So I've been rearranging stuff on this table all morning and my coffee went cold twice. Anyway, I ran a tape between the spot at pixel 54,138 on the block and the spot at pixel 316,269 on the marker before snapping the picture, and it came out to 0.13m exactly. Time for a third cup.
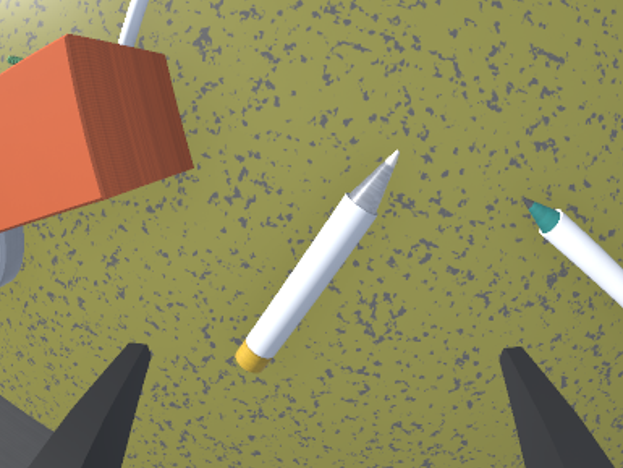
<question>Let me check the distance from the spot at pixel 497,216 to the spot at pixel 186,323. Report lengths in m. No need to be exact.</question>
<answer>Straight line: 0.19m.</answer>
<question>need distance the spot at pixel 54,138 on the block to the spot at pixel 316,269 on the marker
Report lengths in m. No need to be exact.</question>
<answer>Based on your figure, 0.13m.</answer>
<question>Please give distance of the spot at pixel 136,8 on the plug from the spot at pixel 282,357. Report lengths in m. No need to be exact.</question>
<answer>I get 0.21m.</answer>
